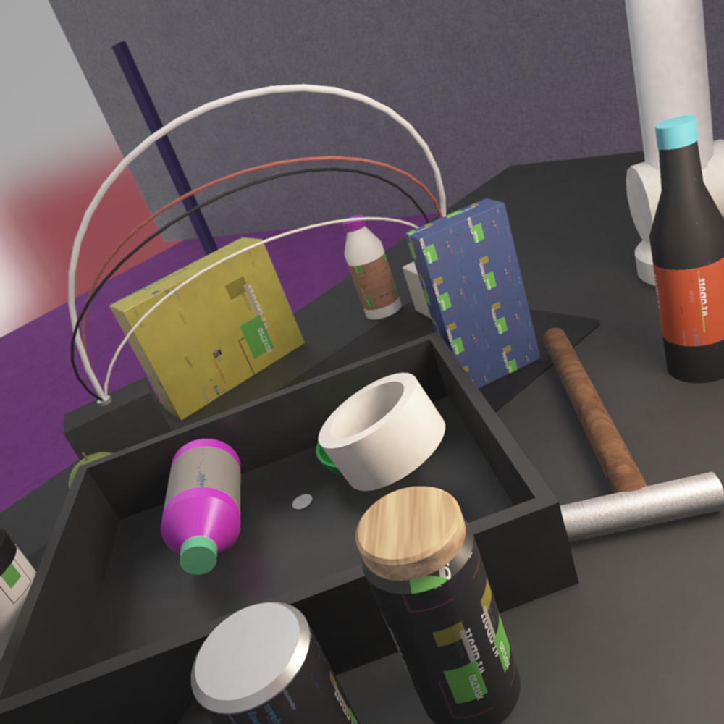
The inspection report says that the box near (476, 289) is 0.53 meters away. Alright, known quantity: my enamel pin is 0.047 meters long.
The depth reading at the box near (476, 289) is 0.53 meters.
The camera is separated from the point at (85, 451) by 0.61 meters.
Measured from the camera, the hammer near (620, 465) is 0.401 meters away.
